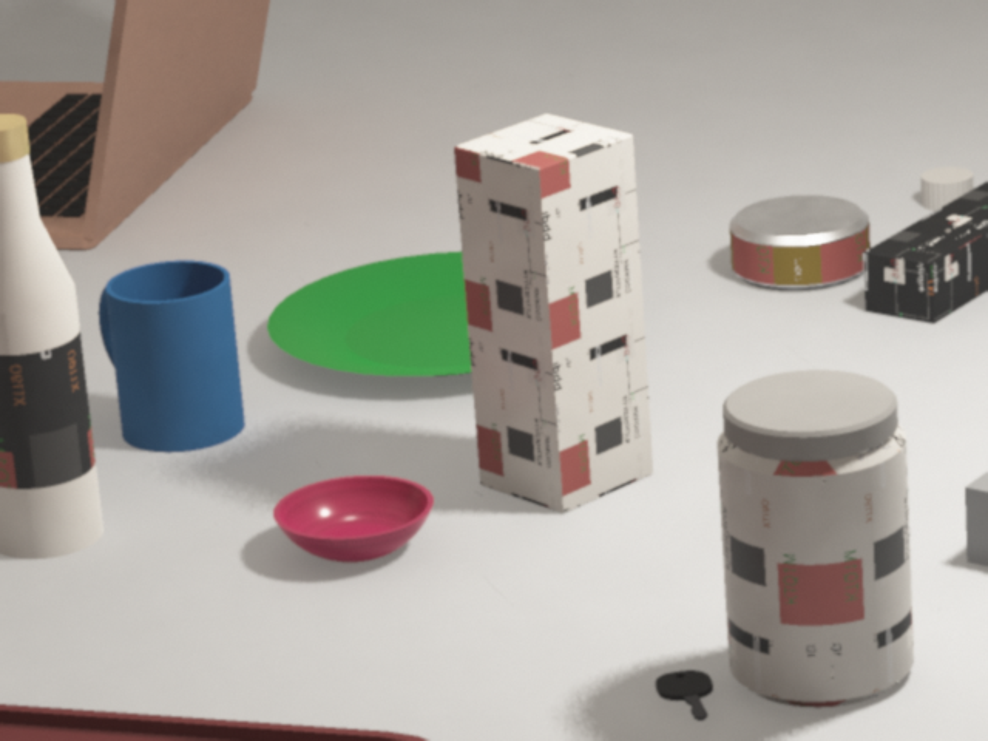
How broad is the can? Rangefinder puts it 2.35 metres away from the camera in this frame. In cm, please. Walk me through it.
Depth ≈ 235.0 cm (as stated)
Edges: (730, 246), (869, 239)
Span in pixels = √((869 - 730)² + (246 - 239)²) = 139 px
Focal length ≈ 3890 px
Actual span = depth · span in pixels / focal length = 235.0 · 139 / 3890 = 8.4 cm
